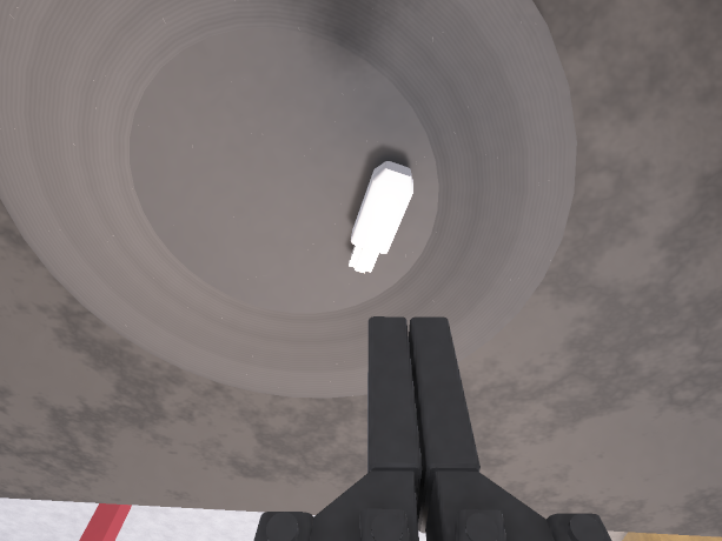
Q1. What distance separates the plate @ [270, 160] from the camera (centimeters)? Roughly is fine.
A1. 20

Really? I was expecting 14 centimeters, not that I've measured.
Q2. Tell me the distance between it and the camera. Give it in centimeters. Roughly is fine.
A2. 20

